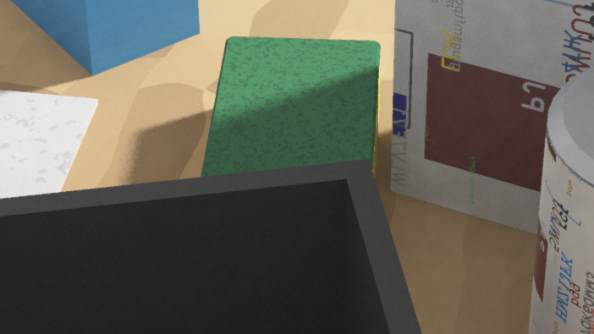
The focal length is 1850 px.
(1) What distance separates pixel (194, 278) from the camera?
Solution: It's about 0.571 m away.
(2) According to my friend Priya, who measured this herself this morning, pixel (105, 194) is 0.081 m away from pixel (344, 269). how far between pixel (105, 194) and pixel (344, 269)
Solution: 0.081 m, as you mentioned.
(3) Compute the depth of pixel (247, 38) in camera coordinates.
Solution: The depth is 0.697 m.
